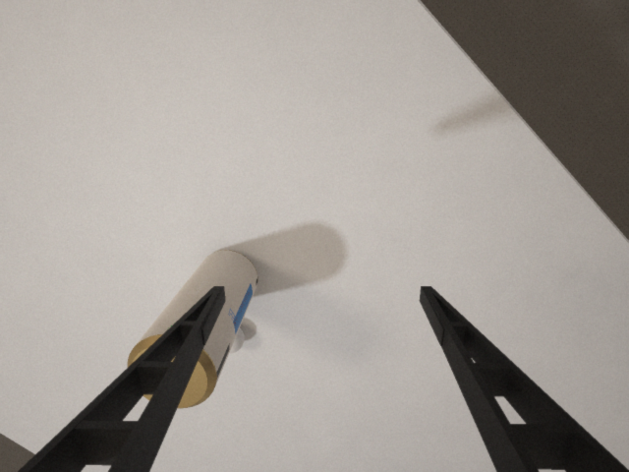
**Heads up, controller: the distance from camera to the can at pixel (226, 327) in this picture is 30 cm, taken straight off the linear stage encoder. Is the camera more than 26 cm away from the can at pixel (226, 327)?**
yes

